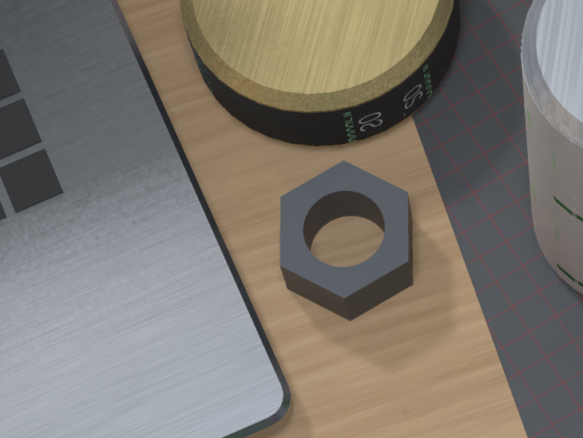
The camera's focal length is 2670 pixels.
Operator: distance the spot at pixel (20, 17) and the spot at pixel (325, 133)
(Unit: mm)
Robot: 108 mm
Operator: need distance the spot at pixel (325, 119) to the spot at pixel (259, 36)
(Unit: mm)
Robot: 32 mm
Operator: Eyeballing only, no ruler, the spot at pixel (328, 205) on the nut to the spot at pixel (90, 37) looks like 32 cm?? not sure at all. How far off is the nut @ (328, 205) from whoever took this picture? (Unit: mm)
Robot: 810 mm
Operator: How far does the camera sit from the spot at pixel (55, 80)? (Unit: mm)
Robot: 836 mm
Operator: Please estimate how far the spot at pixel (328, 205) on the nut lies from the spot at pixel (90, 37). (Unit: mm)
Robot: 96 mm
